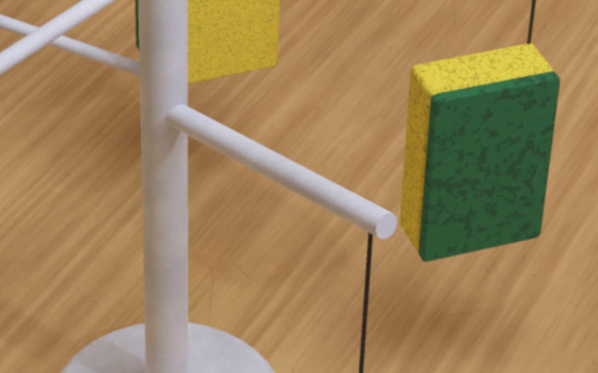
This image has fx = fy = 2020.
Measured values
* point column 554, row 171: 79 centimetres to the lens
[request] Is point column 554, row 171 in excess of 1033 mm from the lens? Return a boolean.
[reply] false
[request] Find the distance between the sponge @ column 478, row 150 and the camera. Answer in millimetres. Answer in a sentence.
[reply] It's 629 mm away.
